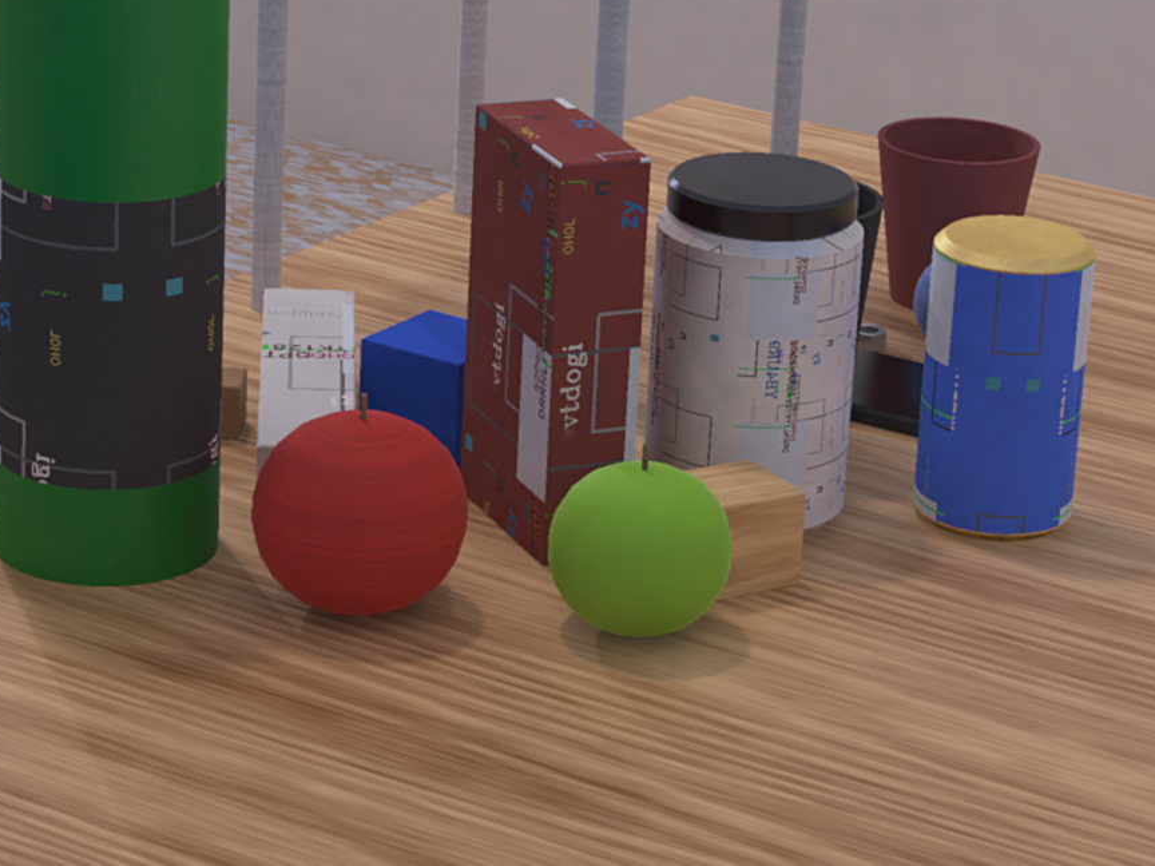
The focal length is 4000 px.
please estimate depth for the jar 1.59 meters
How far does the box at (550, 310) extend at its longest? 0.19 meters
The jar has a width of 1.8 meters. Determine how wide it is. About 0.08 meters, going by the photo. Is 1.8 meters a typo?
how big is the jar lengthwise 0.13 meters
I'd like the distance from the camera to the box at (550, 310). 1.55 meters
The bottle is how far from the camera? 1.49 meters
